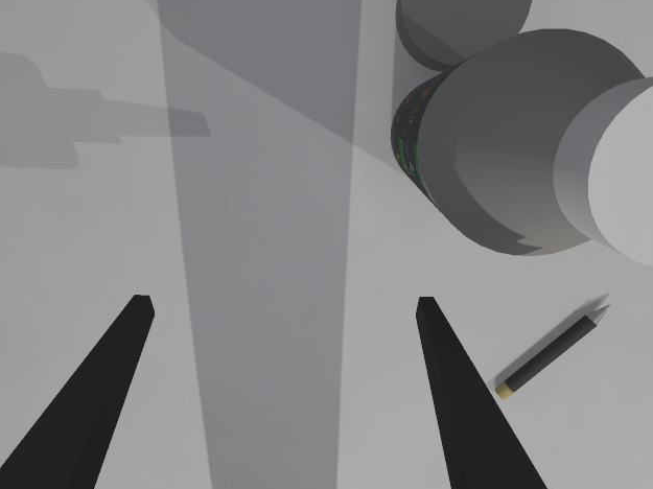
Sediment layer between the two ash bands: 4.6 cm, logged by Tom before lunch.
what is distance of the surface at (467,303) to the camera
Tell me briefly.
The z-distance from the camera to the surface at (467,303) is 28.6 cm.

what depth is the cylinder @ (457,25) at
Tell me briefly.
The range from the camera to the cylinder @ (457,25) is 21.7 cm.

